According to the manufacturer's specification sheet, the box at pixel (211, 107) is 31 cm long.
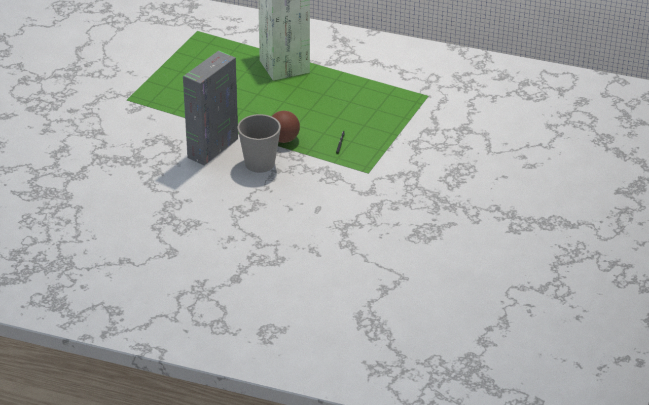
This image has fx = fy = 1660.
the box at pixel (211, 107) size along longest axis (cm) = 31
